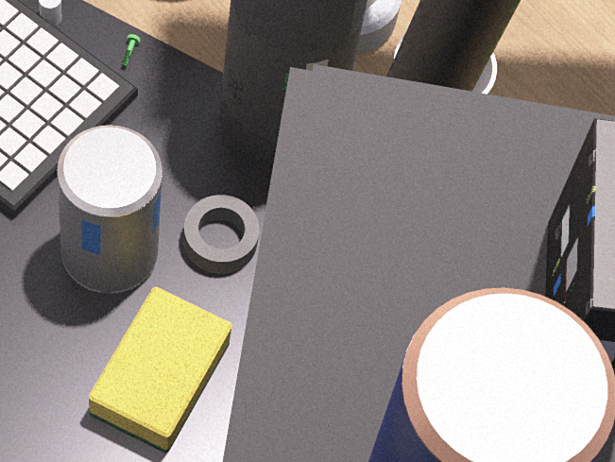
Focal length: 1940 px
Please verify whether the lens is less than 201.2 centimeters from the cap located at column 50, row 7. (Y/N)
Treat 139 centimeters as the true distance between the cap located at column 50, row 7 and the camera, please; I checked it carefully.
Y
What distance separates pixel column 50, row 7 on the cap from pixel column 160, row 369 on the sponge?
29.4 centimeters
